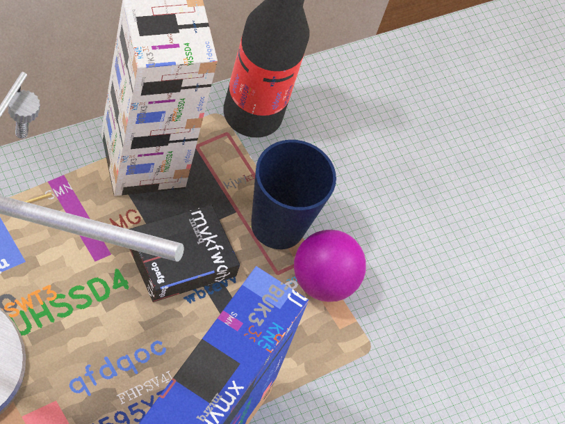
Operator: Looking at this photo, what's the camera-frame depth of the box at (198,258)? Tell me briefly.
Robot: It's about 1.62 meters away.
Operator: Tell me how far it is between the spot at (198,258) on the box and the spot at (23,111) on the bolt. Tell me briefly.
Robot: About 0.33 meters apart.
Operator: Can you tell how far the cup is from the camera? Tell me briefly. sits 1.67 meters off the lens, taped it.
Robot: 1.67 meters from the camera.
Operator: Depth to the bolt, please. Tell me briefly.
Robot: That's 1.34 meters.
